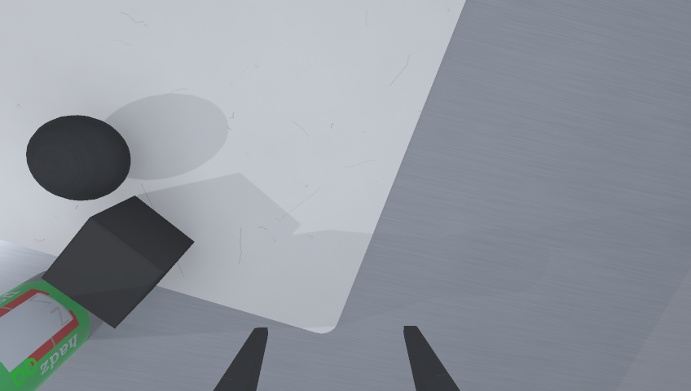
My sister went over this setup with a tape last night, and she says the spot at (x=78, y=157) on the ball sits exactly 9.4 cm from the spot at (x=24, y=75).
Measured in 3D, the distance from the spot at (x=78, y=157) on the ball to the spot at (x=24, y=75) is 9.4 cm.
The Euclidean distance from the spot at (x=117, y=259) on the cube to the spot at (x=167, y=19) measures 16 cm.
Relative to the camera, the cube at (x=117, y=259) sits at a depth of 23.1 cm.
